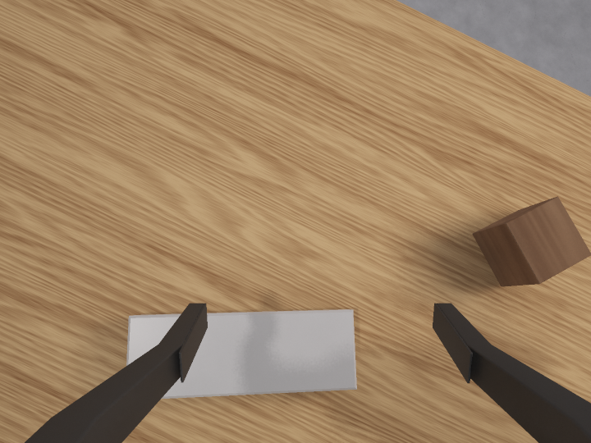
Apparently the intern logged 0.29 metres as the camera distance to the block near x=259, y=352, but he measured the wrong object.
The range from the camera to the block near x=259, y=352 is 0.219 metres.
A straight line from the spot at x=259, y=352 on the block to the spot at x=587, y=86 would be 1.579 metres long.
